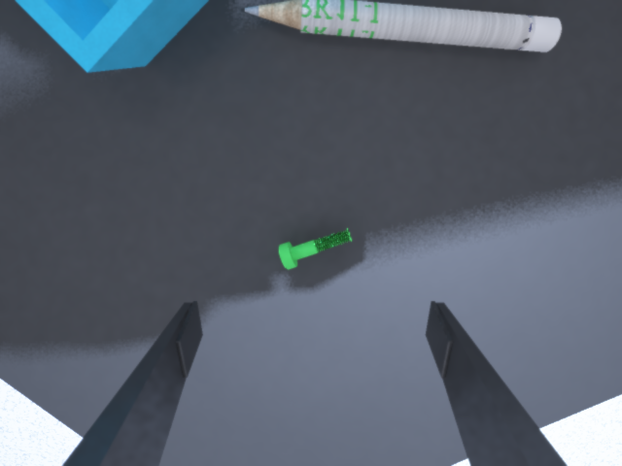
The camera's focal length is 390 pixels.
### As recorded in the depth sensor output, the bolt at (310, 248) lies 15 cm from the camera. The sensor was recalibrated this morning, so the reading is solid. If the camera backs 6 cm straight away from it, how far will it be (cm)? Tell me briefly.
Going by the figure you gave, it's 21 cm.

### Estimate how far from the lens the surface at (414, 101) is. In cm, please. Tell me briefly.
The camera depth at the surface at (414, 101) is 13.5 cm.

